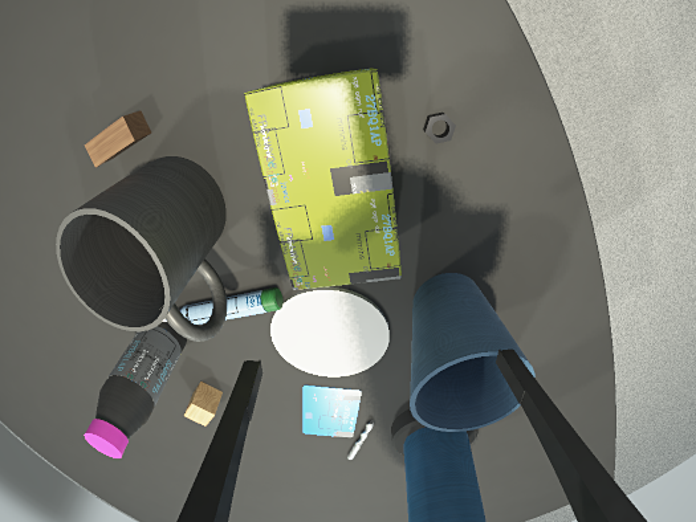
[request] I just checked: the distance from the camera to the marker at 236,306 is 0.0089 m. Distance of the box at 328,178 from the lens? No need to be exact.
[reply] 0.17 m
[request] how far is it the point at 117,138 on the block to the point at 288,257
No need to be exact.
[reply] 0.13 m
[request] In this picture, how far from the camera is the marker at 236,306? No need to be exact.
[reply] That 0.0089 m doesn't fit this picture. I'd estimate 0.26 m.
